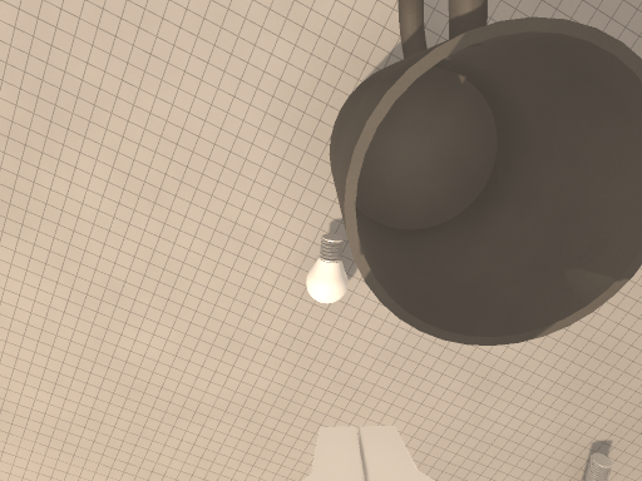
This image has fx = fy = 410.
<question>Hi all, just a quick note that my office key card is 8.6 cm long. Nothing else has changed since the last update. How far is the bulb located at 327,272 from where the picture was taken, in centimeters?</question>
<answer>~21.1 cm</answer>
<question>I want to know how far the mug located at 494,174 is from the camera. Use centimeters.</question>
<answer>~20.7 cm</answer>
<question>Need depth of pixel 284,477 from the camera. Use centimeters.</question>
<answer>~28.1 cm</answer>
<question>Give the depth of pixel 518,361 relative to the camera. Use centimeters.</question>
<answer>~25.4 cm</answer>
